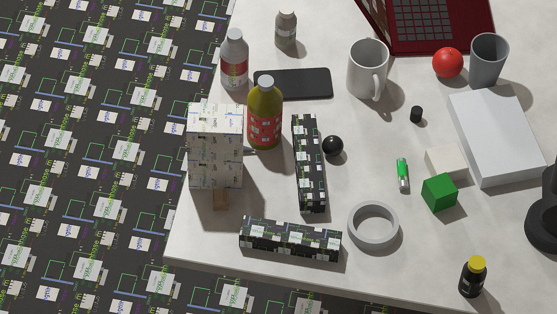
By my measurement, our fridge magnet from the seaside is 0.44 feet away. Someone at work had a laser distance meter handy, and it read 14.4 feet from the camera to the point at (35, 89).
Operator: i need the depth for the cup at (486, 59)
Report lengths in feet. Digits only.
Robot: 10.2
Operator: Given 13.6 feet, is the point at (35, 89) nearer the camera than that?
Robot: no
